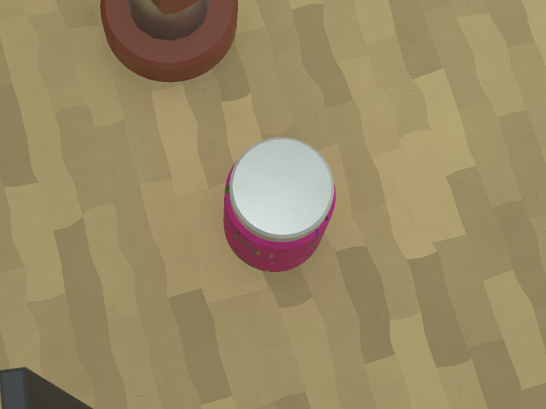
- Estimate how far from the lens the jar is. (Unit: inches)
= 28.5
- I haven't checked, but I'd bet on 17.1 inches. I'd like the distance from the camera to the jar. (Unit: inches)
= 28.5
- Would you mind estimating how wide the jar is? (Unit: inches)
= 2.7
